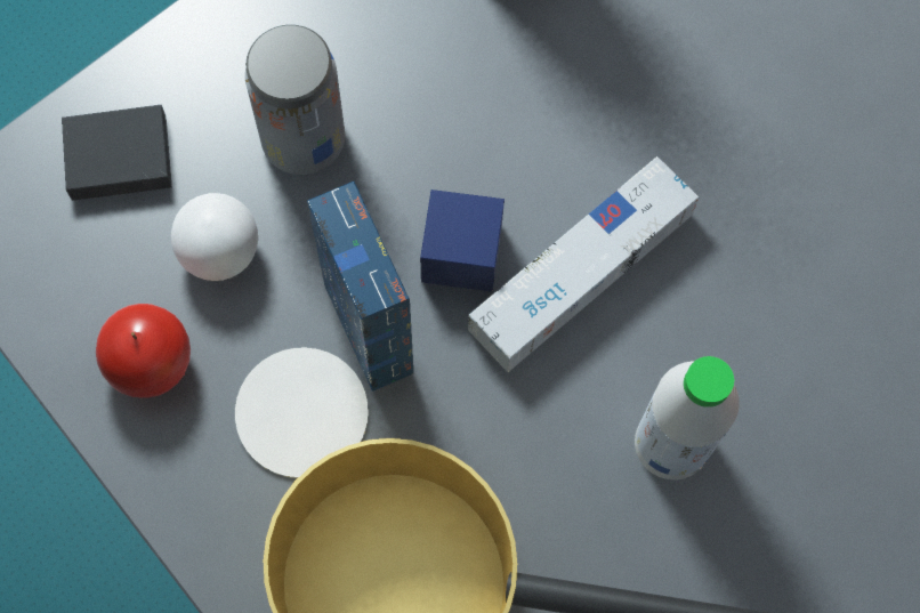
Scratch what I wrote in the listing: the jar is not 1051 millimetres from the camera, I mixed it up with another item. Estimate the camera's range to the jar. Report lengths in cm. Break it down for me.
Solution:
Real span ≈ 6.5 cm
Endpoints: (251, 106), (339, 93)
Span in the image = √((339 - 251)² + (106 - 93)²) = 89 px
Focal length ≈ 1600 px
Depth = focal length · real span / span in the image = 1600 · 6.5 / 89 = 116.9 cm
